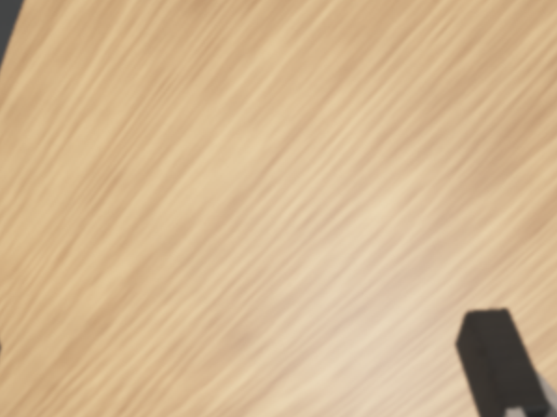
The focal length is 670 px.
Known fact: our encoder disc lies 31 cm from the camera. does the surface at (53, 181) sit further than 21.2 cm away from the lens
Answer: No
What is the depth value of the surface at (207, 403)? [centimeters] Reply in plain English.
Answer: Measured from the camera, the surface at (207, 403) is 22.1 cm away.
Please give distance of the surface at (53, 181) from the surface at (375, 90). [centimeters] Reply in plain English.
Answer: In the real scene, the surface at (53, 181) and the surface at (375, 90) are separated by 8.8 cm, point to point.
